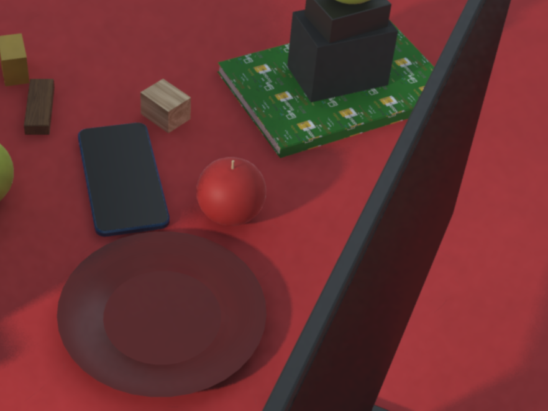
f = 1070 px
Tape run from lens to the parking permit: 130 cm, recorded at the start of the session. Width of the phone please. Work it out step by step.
Distance from the camera ≈ 112.2 cm
Edge pixels: (86, 185), (158, 172)
Size in the image = sqrt((158 - 86)^2 + (185 - 172)^2) = 73 px
True size = distance from the camera * size in the image / focal length = 112.2 * 73 / 1070 = 7.7 cm
